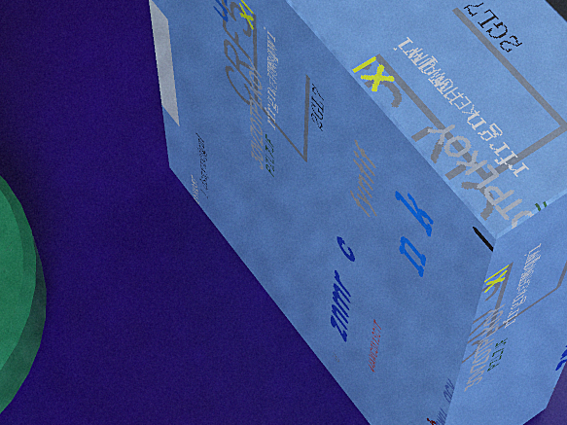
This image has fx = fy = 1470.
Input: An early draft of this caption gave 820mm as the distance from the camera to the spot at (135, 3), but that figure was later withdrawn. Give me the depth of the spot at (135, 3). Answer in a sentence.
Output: The distance from the camera to the spot at (135, 3) is 627mm.
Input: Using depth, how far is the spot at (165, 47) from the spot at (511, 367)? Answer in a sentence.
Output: In the real scene, the spot at (165, 47) and the spot at (511, 367) are separated by 159mm, point to point.
